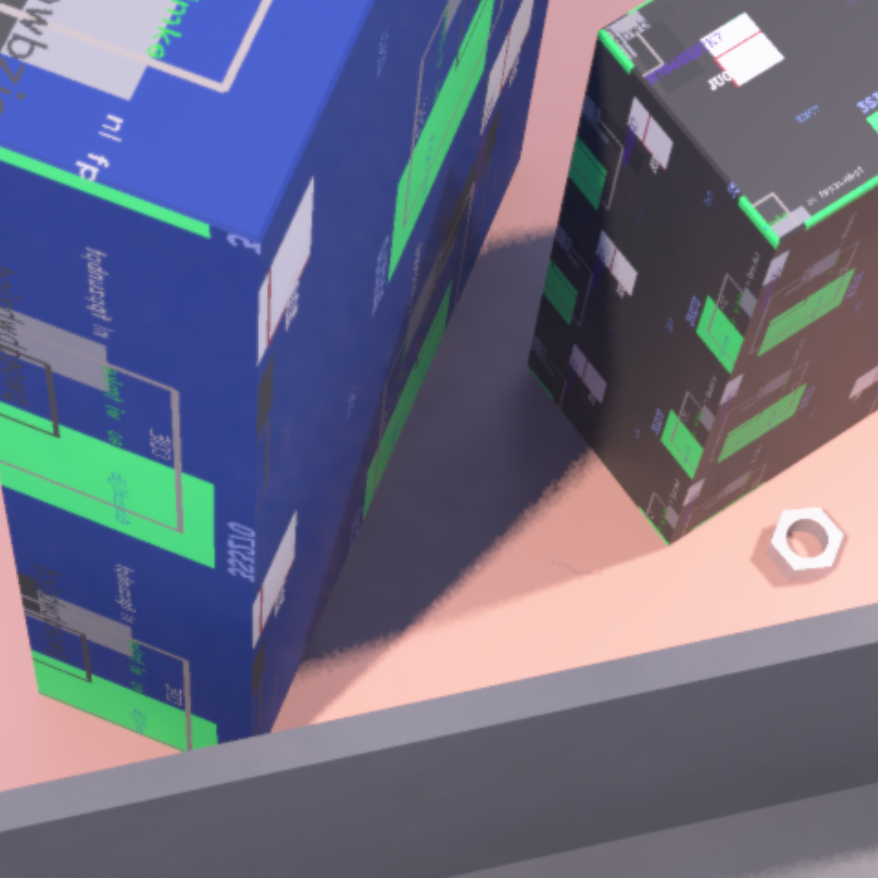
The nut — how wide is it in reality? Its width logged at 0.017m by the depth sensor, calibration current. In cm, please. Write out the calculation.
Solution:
True size ≈ 1.7 cm (as stated)
So the width is 1.7 cm.
